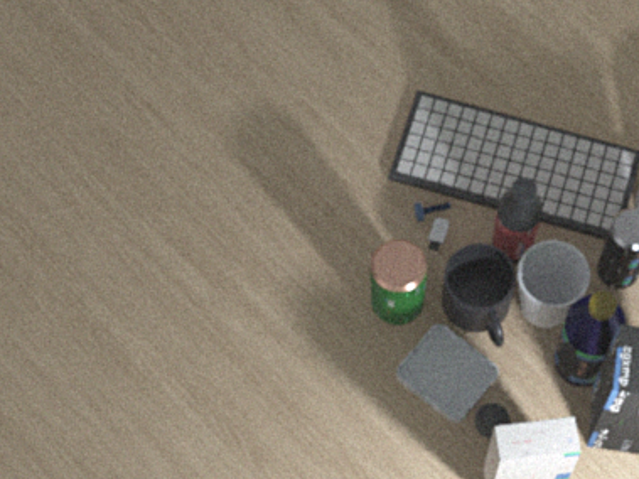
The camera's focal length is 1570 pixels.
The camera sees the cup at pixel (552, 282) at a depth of 1.9m.
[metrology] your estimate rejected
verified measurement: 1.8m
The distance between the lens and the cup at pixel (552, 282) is 1.8m.
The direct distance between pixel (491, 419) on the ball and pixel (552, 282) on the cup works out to 0.2m.
